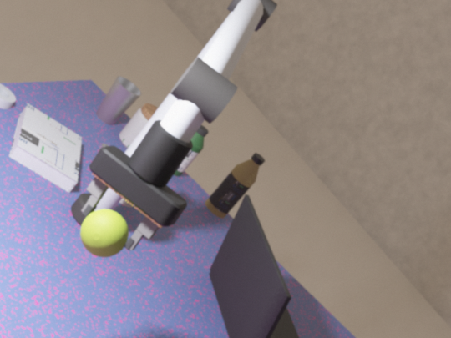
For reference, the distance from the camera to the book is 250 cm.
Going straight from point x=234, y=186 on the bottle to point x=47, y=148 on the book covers 70 cm.
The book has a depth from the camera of 250 cm.
